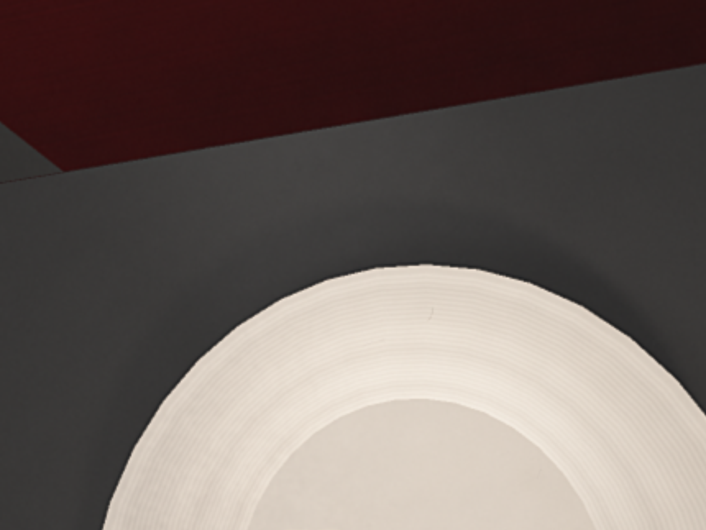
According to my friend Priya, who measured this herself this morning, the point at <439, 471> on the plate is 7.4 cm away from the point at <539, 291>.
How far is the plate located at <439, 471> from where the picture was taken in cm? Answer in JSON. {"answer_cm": 24.7}
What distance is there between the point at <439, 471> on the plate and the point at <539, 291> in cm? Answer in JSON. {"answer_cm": 7.4}
